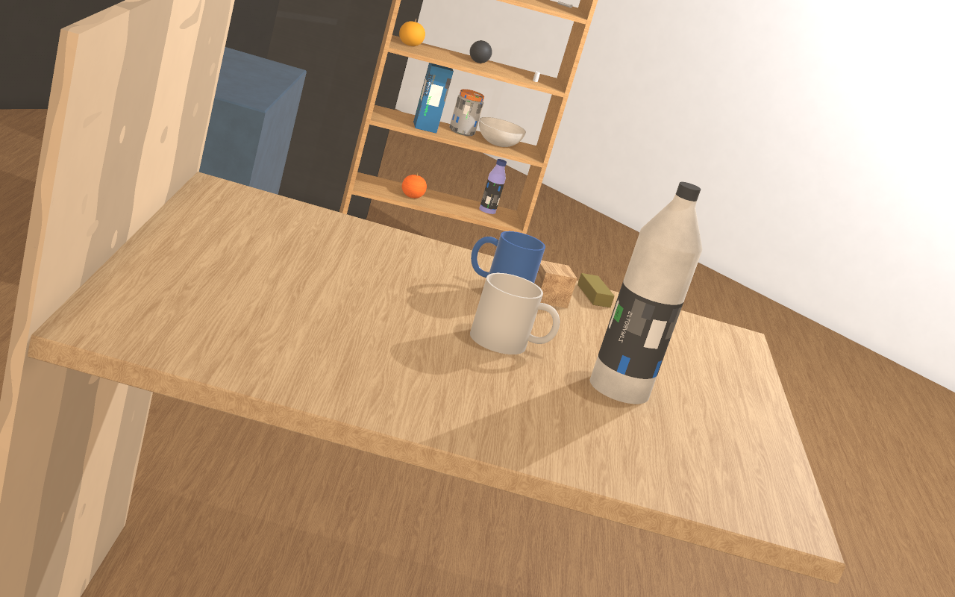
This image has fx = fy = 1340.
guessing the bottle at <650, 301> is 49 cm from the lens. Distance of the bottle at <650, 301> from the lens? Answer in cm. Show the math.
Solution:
Physical size ≈ 8.7 cm
Endpoints: (623, 281), (683, 302)
Size in the image = √((683 − 623)² + (302 − 281)²) = 64 px
Distance = focal length × physical size ÷ size in the image = 1340 × 8.7 ÷ 64 = 182.2 cm
